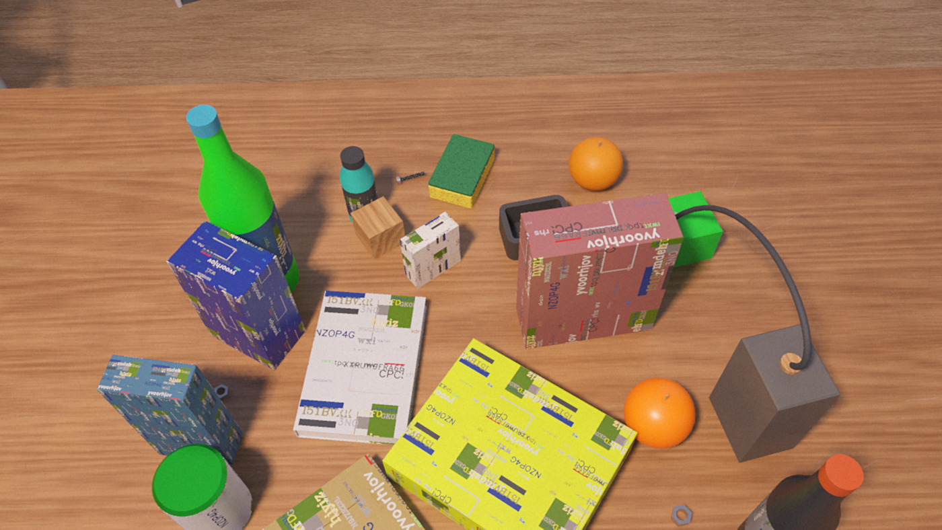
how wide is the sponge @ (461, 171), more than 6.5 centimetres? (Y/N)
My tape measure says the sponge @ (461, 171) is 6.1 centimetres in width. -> N
